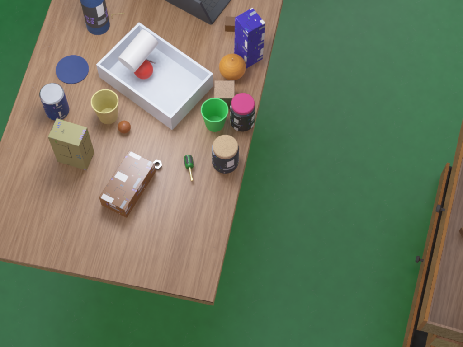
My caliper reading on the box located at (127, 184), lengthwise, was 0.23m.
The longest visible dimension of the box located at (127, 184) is 0.23m.
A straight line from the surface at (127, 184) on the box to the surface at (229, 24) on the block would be 0.84m long.
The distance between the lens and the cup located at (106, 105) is 3.55m.
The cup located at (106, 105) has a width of 0.1m.
